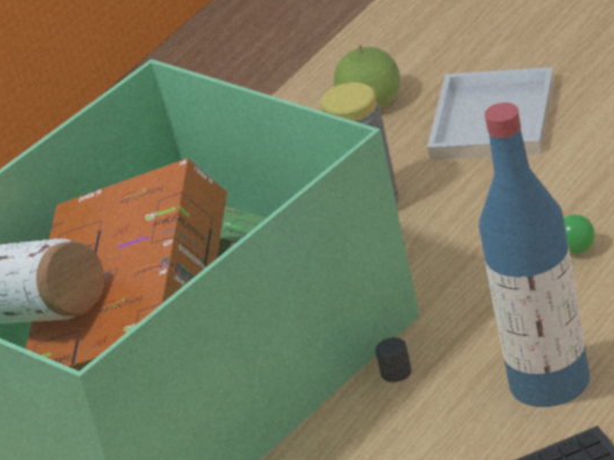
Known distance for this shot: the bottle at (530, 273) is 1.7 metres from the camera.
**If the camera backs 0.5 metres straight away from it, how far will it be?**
2.2 metres

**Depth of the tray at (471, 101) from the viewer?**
about 2.1 metres

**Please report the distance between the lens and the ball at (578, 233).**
about 1.9 metres

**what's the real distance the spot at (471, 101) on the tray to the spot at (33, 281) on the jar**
about 0.5 metres

